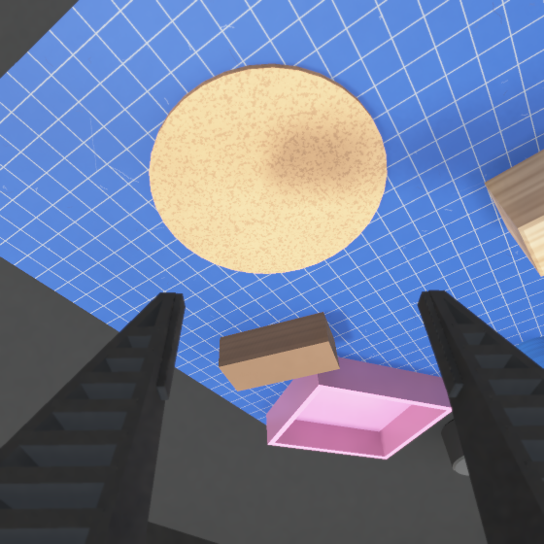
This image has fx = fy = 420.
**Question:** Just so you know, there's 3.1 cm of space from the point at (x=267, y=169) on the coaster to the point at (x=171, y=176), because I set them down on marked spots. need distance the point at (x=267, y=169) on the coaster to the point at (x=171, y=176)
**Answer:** 3.1 cm

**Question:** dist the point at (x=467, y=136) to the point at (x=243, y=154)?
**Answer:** ~7.2 cm

